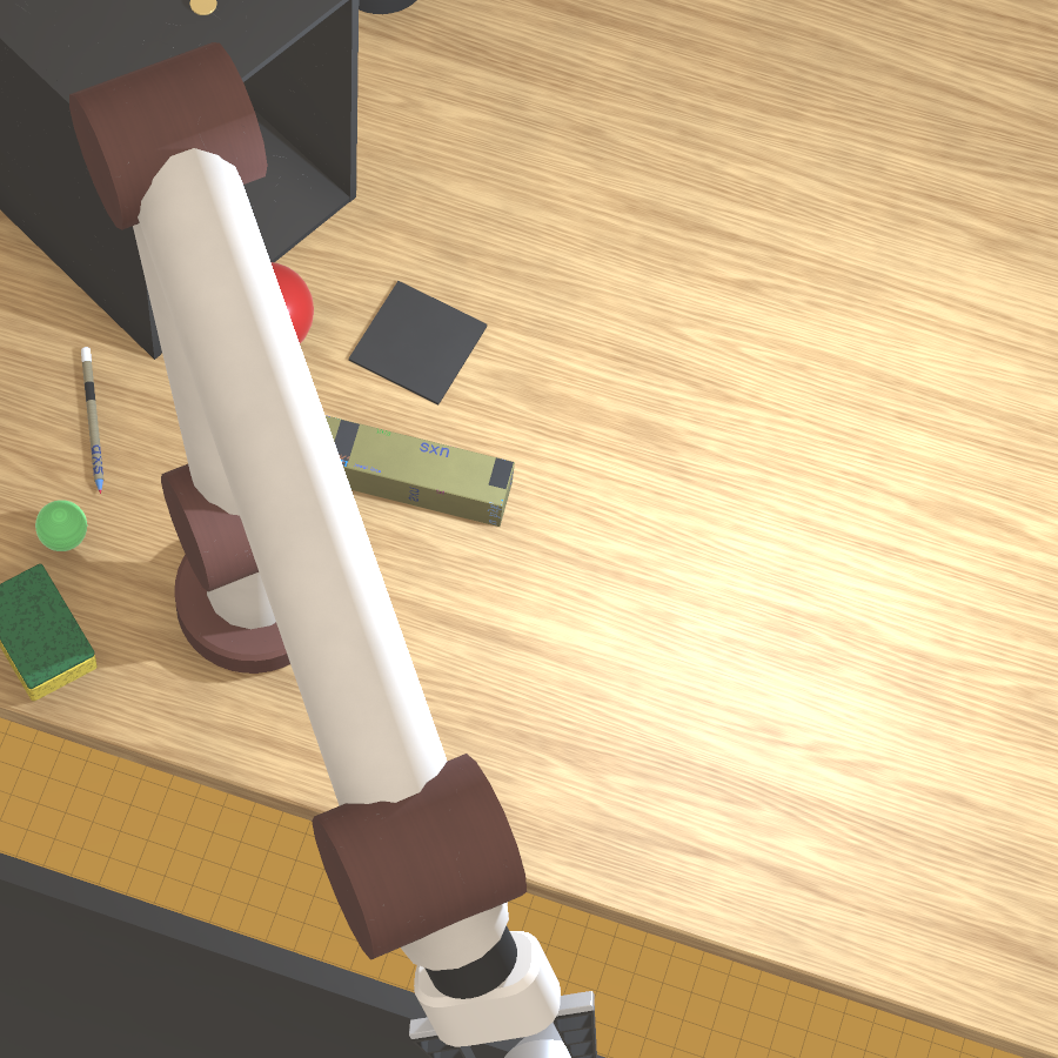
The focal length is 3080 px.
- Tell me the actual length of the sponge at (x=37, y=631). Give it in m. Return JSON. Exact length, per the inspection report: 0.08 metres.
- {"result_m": 0.08}
